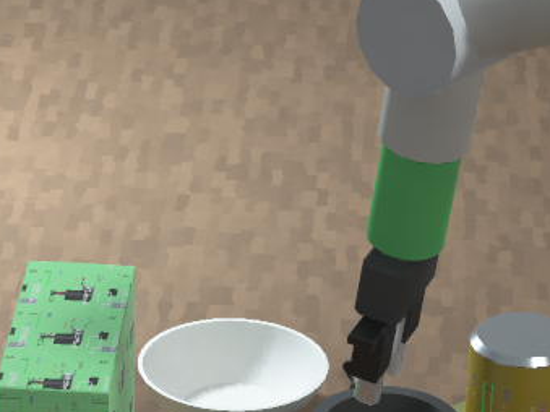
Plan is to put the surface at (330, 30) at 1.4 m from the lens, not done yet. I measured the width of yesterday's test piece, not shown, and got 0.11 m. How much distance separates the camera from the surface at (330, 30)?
2.83 m
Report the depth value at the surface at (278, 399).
2.28 m
